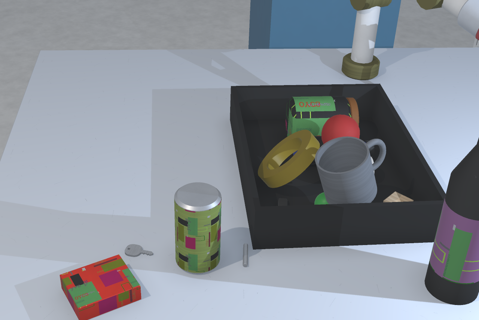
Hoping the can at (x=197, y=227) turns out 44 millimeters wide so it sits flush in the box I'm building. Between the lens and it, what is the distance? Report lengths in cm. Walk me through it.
Real size ≈ 6.4 cm
Opposite edges: (174, 227), (220, 227)
Size in pixels = 220 - 174 = 46 px
Focal length ≈ 680 px
Distance from the camera = focal length * real size / size in pixels = 680 * 6.4 / 46 = 94.6 cm
